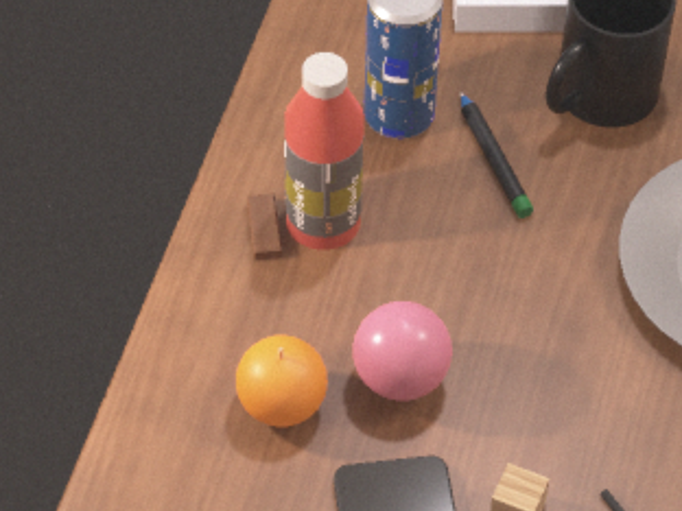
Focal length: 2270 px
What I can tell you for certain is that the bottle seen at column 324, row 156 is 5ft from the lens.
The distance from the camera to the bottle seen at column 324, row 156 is 5ft.
